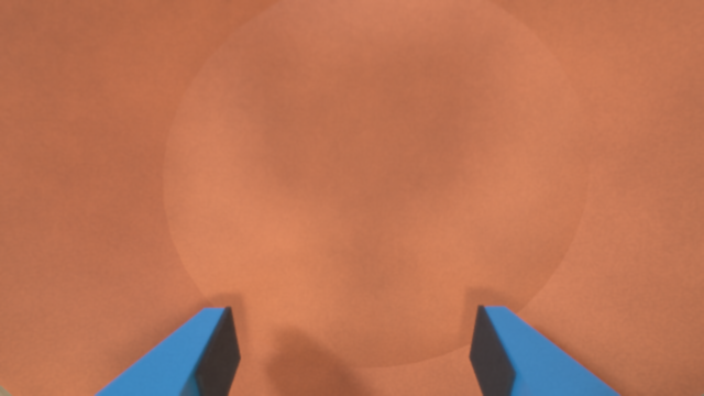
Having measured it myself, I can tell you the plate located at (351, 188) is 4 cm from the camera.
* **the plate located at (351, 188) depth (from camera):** 4 cm.
